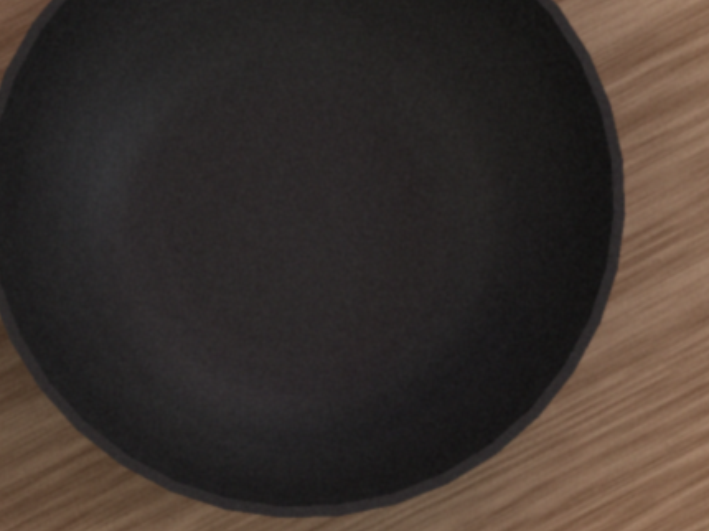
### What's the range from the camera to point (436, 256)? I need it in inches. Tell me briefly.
Roughly 45.5 inches.

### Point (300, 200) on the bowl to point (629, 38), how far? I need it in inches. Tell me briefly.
It's about 4 inches.

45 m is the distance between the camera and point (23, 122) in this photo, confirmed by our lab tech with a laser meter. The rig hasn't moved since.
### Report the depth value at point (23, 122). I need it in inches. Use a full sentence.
I think there's been a mix-up: it looks like 44.6 inches, not 45 m.

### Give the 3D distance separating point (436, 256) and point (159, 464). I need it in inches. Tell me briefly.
Around 4 inches, point to point.

